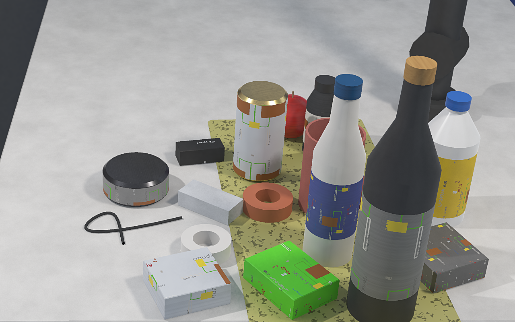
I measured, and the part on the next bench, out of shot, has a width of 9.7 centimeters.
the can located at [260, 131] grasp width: 6.5 centimeters
